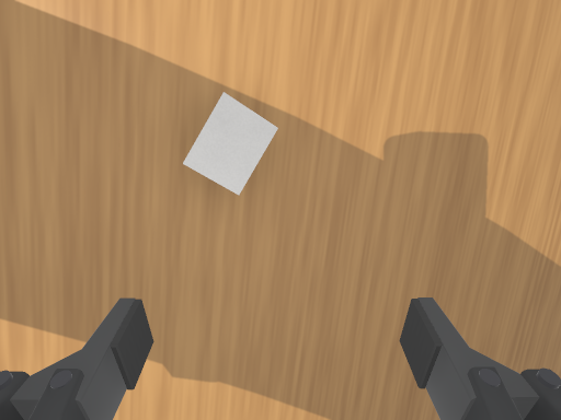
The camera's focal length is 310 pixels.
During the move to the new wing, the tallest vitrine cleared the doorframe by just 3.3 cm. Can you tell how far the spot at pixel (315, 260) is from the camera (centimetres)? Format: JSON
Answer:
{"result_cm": 14.5}
